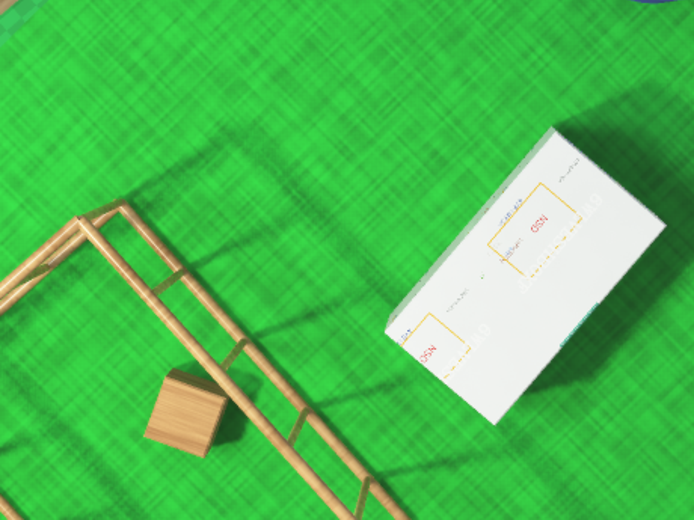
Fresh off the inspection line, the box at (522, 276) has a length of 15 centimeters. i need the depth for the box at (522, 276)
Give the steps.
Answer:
Real span ≈ 15.0 cm (from the question)
Endpoints: (437, 375), (609, 175)
Apparent span = √((609 - 437)² + (375 - 175)²) = 264 px
Focal length ≈ 2360 px
Distance = focal length · real span / apparent span = 2360 · 15.0 / 264 = 134.1 cm
